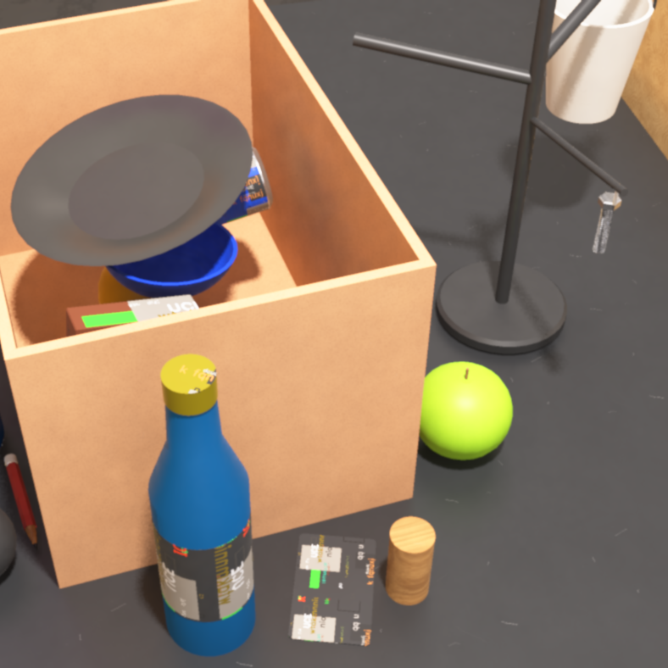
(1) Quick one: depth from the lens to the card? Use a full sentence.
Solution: The card is at a depth of 79.8 cm.
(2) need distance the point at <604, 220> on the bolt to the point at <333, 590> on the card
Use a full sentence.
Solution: Between the point at <604, 220> on the bolt and the point at <333, 590> on the card, the distance is 30.6 cm.
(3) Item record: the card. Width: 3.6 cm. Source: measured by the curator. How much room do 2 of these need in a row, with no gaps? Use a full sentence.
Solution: That comes to 7.2 cm.
